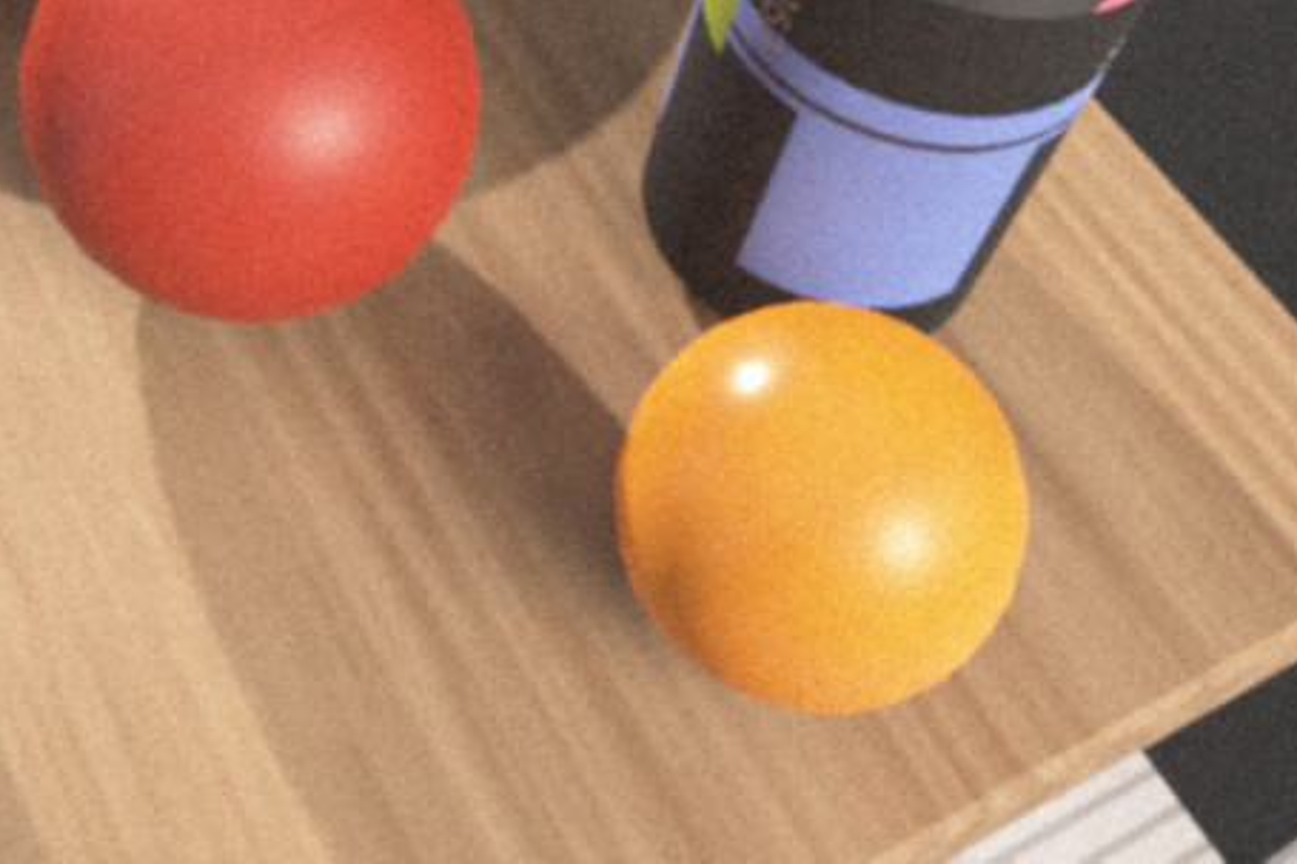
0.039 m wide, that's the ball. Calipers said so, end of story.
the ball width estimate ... 0.039 m
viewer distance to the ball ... 0.168 m
